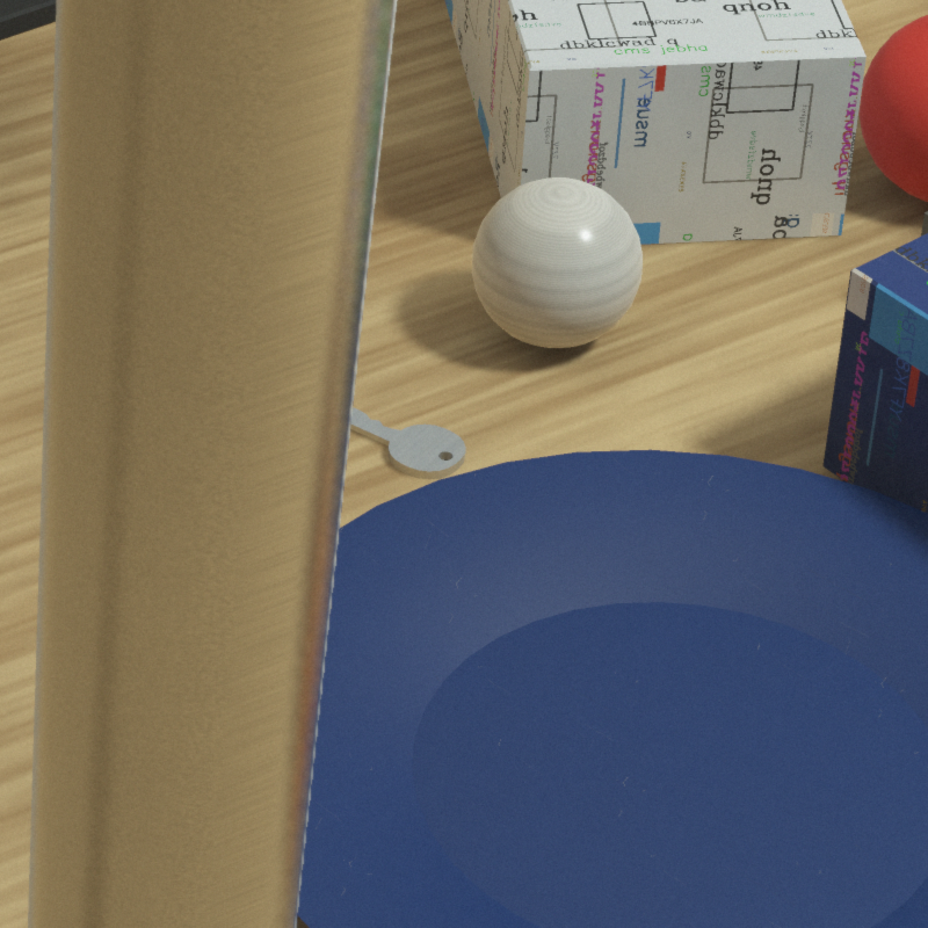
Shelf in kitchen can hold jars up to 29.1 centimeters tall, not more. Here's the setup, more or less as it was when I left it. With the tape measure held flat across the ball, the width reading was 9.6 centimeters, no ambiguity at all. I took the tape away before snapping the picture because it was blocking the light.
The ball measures 9.6 centimeters across.
